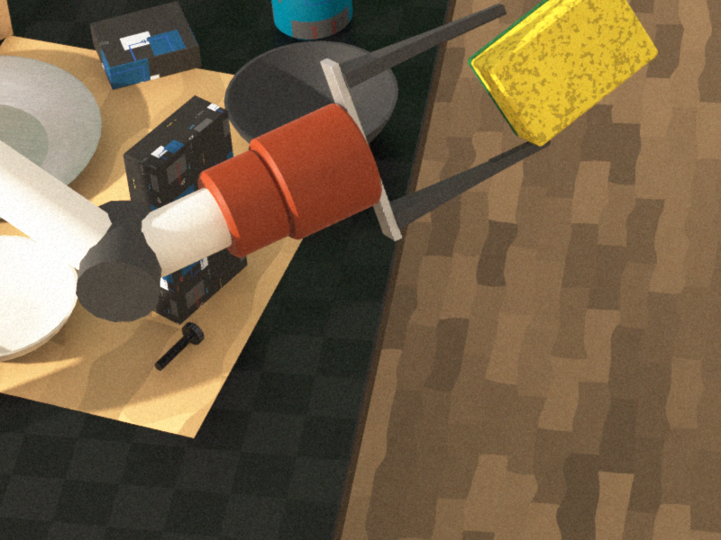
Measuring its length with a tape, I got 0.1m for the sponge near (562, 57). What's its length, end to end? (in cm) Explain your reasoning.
Physical size = 10.0 cm (from the question)
No estimate is needed, so the answer is 10.0 cm.
